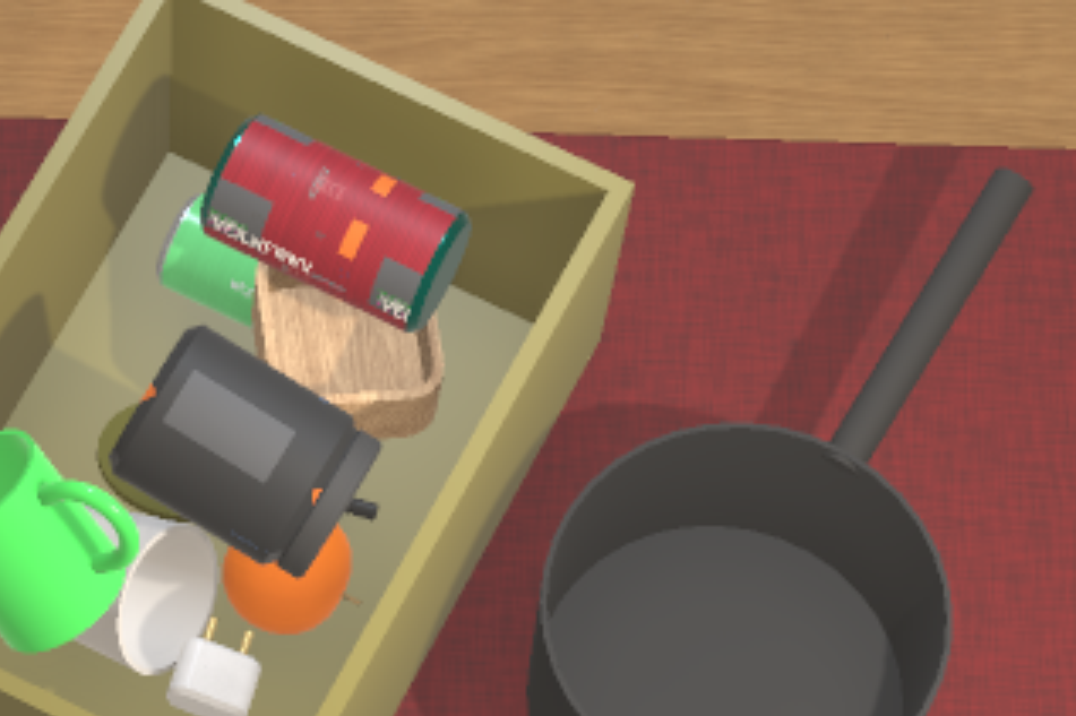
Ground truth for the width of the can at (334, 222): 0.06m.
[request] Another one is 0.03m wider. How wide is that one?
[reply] 0.09m
